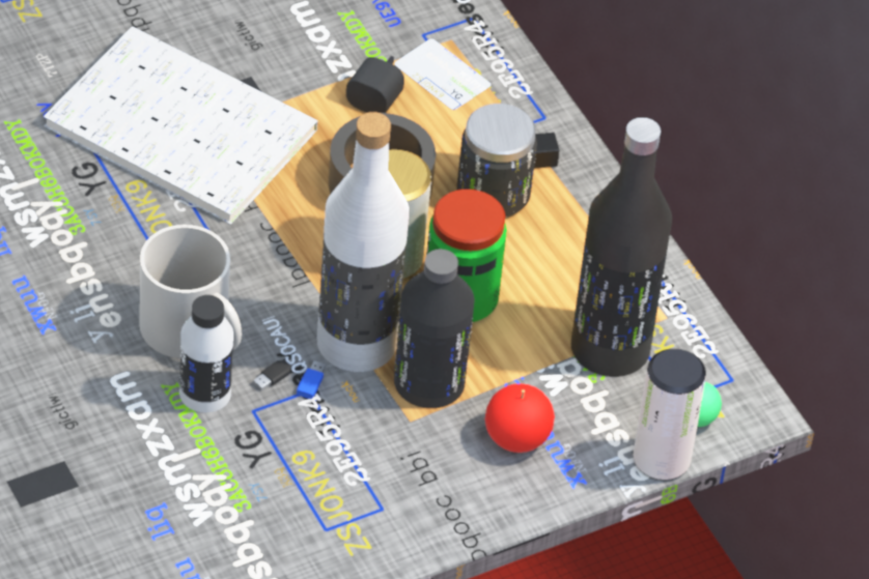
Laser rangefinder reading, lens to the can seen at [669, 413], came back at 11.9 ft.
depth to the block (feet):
12.9
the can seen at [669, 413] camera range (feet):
11.9
